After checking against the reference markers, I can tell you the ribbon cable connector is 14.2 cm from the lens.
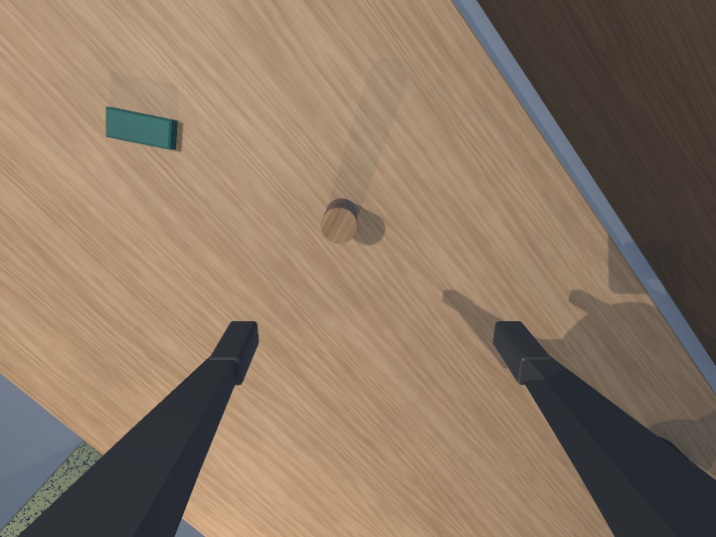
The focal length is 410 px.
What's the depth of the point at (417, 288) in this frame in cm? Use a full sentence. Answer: Relative to the camera, the point at (417, 288) sits at a depth of 36.5 cm.
